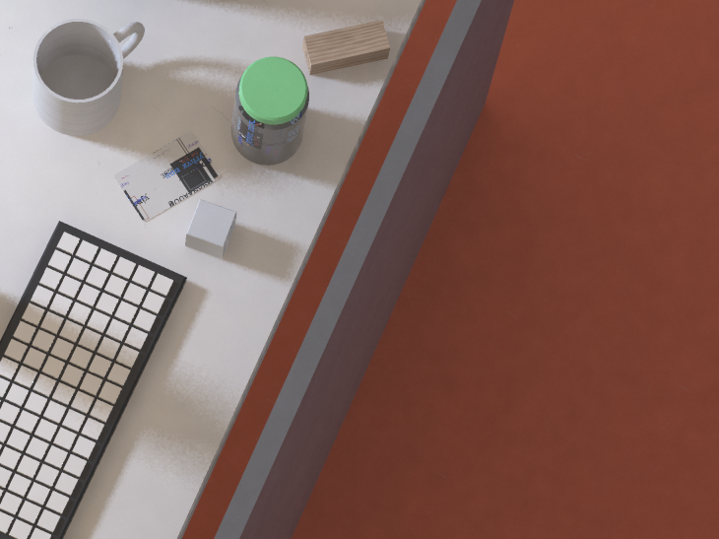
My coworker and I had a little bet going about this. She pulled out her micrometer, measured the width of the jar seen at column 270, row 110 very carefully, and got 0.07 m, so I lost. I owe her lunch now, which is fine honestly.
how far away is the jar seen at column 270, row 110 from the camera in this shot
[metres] 4.37 m
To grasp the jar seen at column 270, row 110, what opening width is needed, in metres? 0.07 m
